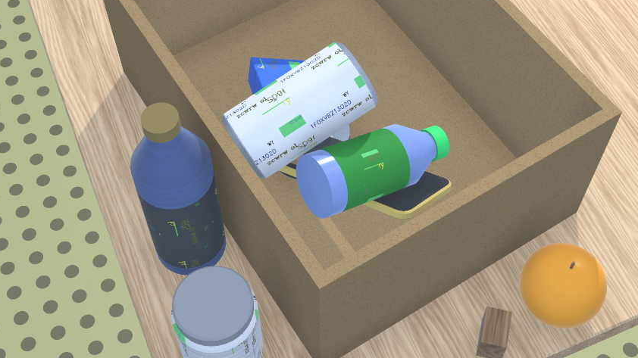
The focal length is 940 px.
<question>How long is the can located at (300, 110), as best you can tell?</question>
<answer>Probably 0.121 metres.</answer>
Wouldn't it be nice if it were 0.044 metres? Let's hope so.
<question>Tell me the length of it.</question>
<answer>It's about 0.121 metres long.</answer>
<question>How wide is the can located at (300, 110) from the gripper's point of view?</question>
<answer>About 0.064 metres.</answer>
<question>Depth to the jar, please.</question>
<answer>I'd estimate 0.756 metres.</answer>
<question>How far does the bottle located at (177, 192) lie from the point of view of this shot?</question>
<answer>Maybe 0.771 metres.</answer>
